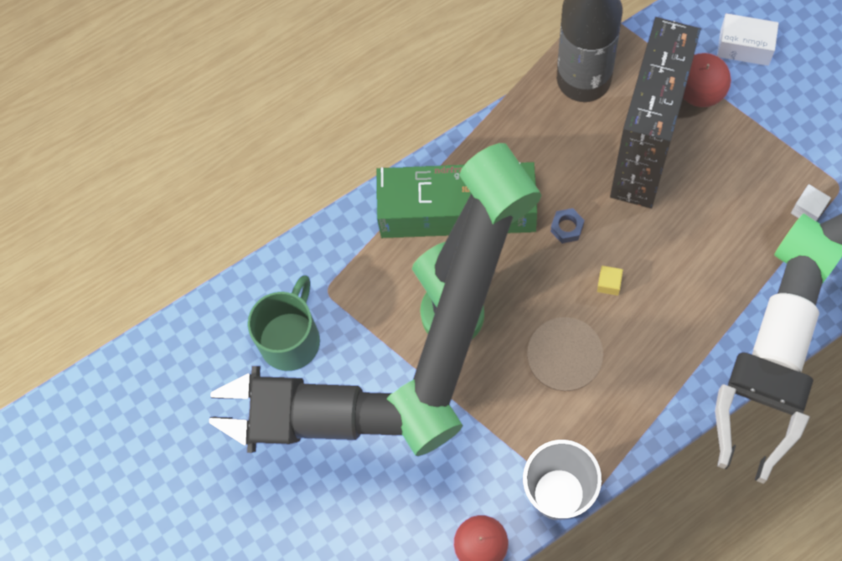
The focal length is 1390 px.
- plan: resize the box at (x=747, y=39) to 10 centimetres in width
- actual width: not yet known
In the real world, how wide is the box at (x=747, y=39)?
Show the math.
Distance from the camera ≈ 188.1 cm
Opposite edges: (720, 35), (775, 44)
Apparent size = √((775 - 720)² + (44 - 35)²) = 56 px
Real size = distance from the camera · apparent size / focal length = 188.1 · 56 / 1390 = 7.6 cm
